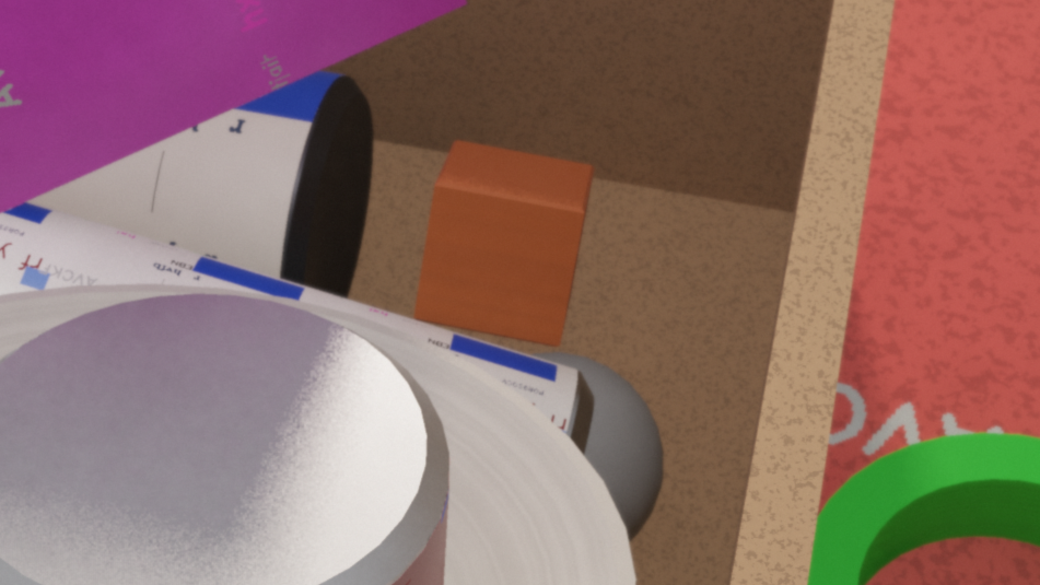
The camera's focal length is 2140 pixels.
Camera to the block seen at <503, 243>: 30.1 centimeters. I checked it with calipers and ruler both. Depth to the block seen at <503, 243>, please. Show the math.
Distance ≈ 30.1 cm (your figure)
There's nothing to calculate: the depth is 30.1 cm.
